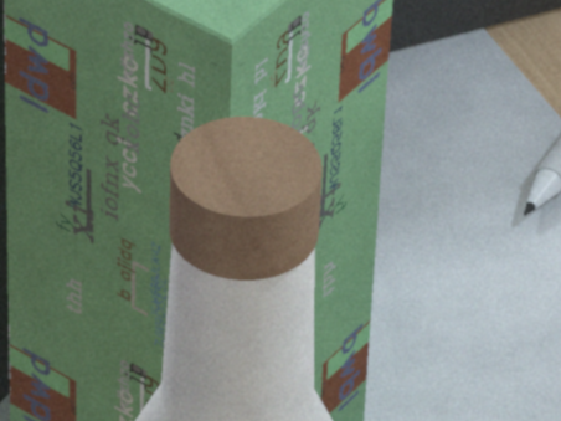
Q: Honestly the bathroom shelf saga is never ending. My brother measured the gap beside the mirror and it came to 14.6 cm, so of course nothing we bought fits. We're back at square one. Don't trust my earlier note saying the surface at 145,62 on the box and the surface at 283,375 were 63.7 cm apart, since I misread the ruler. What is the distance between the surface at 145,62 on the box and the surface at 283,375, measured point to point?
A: approximately 19.6 cm
